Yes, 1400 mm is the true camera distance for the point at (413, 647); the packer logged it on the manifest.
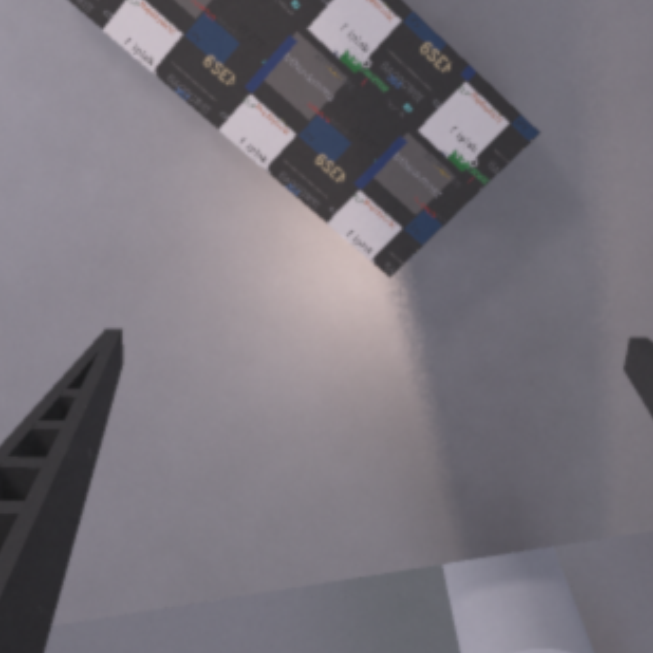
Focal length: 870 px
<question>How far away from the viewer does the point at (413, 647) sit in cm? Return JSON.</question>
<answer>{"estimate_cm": 140}</answer>
